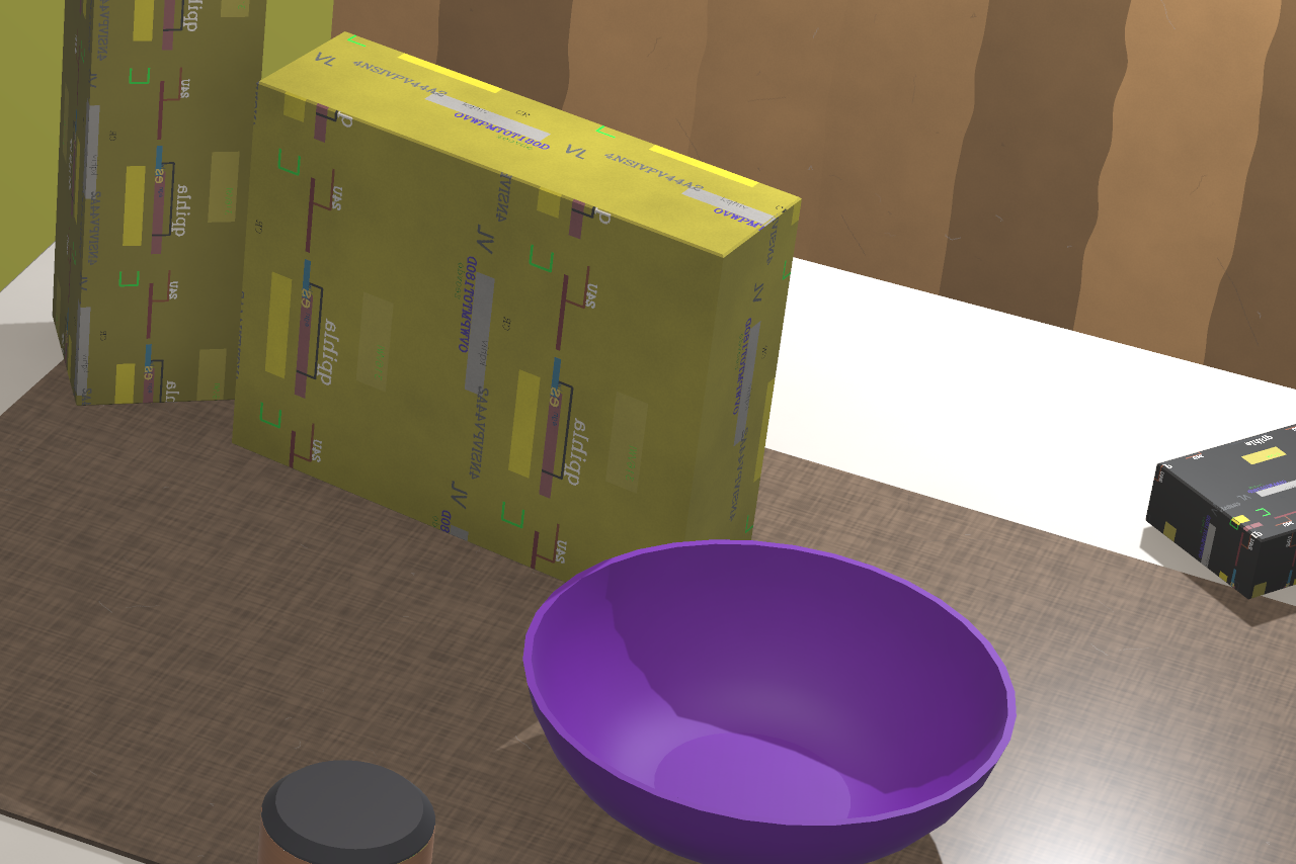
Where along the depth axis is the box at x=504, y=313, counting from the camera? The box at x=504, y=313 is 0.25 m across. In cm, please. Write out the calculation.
Actual span ≈ 25.0 cm (as stated)
Opposite edges: (246, 230), (768, 421)
Apparent span = sqrt((768 - 246)^2 + (421 - 230)^2) = 556 px
Focal length ≈ 4040 px
Depth = focal length * actual span / apparent span = 4040 * 25.0 / 556 = 181.7 cm
